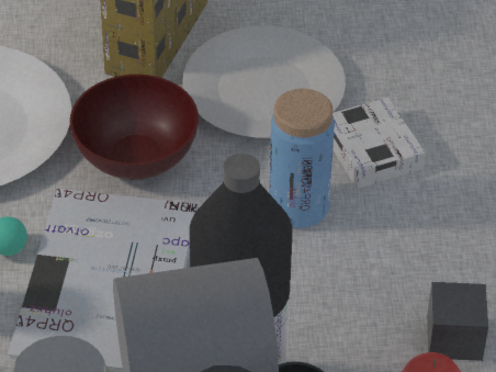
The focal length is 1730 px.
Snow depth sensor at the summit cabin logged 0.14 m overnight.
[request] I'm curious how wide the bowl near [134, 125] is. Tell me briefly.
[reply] I'd put it at 0.13 m.
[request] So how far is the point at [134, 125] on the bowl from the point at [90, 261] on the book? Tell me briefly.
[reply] That's roughly 0.2 m.
